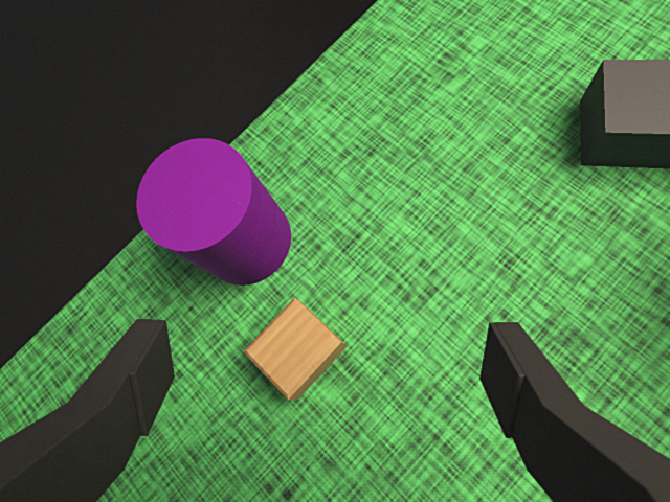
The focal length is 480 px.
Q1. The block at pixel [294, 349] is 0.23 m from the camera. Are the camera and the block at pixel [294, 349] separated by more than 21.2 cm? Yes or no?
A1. Yes.

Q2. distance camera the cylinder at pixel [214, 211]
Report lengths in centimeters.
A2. 20.7 cm.

